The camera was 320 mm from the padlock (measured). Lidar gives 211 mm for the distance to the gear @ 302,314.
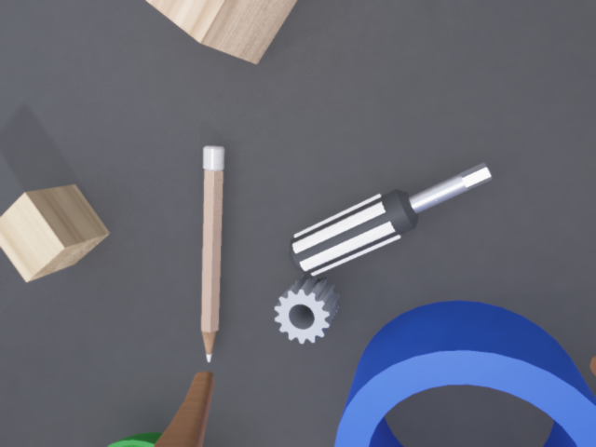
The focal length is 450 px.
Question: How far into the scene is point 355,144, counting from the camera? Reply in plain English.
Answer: The distance from the camera to point 355,144 is 198 mm.

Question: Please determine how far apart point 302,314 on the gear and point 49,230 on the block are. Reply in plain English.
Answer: A straight line from point 302,314 on the gear to point 49,230 on the block would be 127 mm long.

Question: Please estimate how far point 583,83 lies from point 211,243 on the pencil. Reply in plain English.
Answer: From point 211,243 on the pencil to point 583,83 it is 170 mm.

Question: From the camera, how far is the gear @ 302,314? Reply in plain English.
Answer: Seen from the camera, the gear @ 302,314 lies at a depth of 211 mm.

